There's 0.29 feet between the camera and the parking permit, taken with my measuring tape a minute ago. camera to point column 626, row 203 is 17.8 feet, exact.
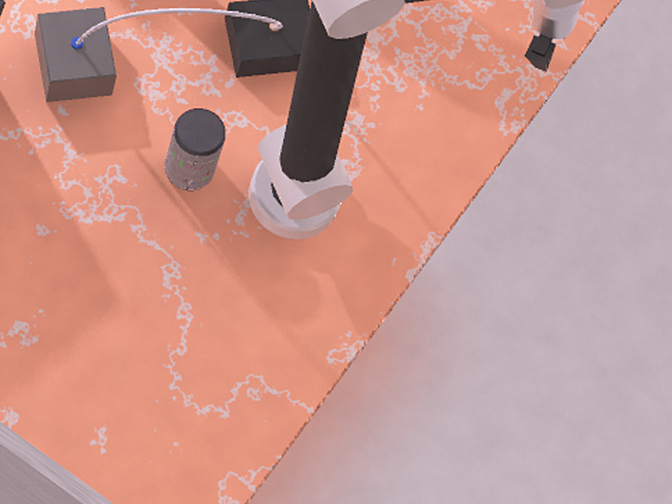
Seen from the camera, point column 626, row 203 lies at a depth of 17.8 feet.
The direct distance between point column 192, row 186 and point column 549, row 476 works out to 3.6 feet.
